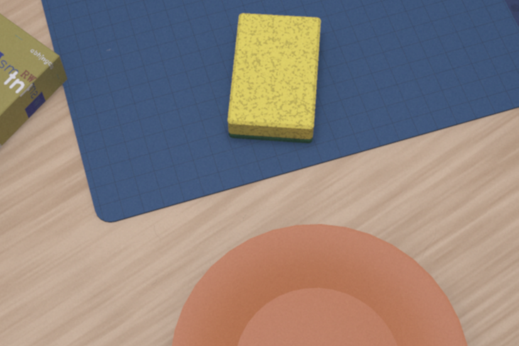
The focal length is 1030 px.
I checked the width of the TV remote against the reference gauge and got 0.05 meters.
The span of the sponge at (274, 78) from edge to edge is 0.06 meters.
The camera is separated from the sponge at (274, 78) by 0.77 meters.
